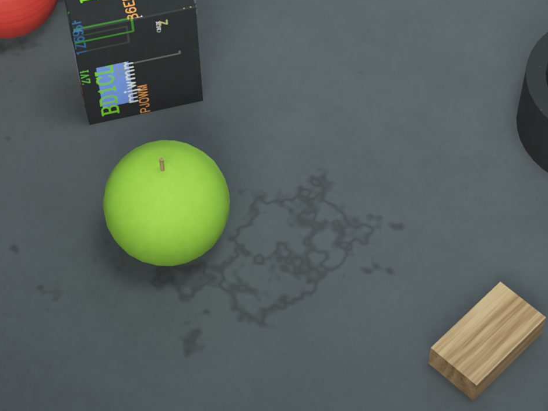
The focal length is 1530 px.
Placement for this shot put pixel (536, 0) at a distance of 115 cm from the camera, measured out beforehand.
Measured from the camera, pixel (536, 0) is 115 cm away.
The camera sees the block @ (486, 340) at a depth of 96.6 cm.
